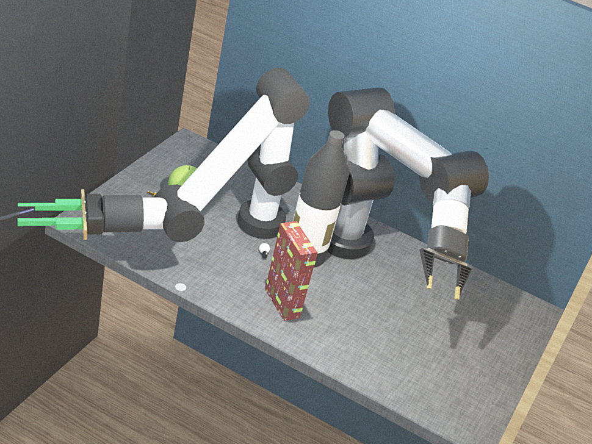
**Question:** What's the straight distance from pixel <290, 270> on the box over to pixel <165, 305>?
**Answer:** ~135 cm

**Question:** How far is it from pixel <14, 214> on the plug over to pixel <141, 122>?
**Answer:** ~152 cm

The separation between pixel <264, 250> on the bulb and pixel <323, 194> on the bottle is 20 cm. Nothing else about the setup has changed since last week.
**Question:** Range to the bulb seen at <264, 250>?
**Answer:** ~209 cm

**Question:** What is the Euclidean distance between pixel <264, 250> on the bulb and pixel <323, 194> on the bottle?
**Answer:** 20 cm

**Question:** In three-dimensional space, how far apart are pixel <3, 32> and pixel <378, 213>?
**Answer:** ~100 cm

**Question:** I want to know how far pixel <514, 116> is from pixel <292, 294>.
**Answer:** ~66 cm

